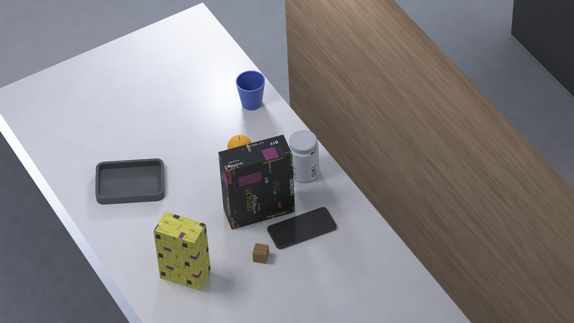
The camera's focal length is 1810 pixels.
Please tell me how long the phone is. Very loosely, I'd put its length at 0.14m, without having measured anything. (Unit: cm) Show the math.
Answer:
Distance from the camera: about 420.0 cm
Endpoints: (271, 238), (331, 217)
Size in pixels = sqrt((331 - 271)^2 + (238 - 217)^2) = 64 px
Physical size = distance from the camera * size in pixels / focal length = 420.0 * 64 / 1810 = 14.9 cm
